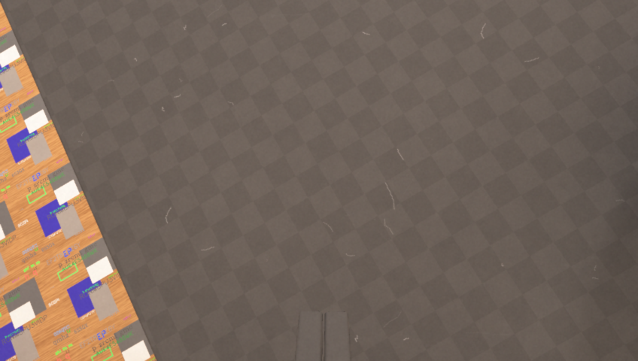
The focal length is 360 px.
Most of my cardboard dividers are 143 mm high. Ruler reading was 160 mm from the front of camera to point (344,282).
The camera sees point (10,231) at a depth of 904 mm.
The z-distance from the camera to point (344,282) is 160 mm.
